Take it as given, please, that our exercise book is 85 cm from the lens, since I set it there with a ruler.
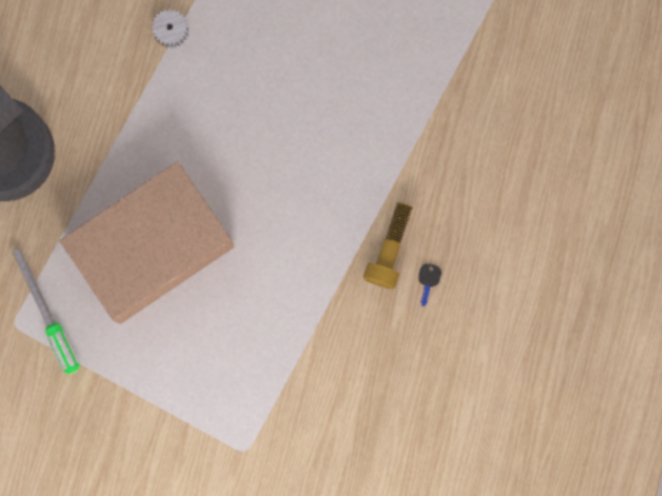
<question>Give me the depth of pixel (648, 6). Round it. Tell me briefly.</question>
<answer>Pixel (648, 6) has a depth from the camera of 120 cm.</answer>
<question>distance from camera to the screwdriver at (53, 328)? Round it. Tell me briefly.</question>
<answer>The depth of the screwdriver at (53, 328) is 113 cm.</answer>
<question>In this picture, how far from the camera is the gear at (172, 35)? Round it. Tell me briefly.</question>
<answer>The scene depth at the gear at (172, 35) is 117 cm.</answer>
